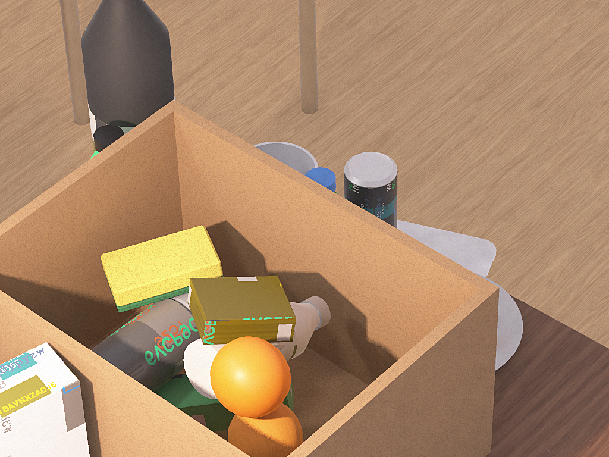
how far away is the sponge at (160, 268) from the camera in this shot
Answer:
In camera coordinates, the sponge at (160, 268) has a depth of 2.13 m.
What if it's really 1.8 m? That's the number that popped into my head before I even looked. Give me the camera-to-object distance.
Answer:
The depth at the sponge at (160, 268) is 2.13 m.
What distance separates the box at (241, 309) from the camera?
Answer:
The range from the camera to the box at (241, 309) is 2.05 m.
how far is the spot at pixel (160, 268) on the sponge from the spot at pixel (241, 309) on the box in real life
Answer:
Measured in 3D, the distance from the spot at pixel (241, 309) on the box to the spot at pixel (160, 268) on the sponge is 0.12 m.
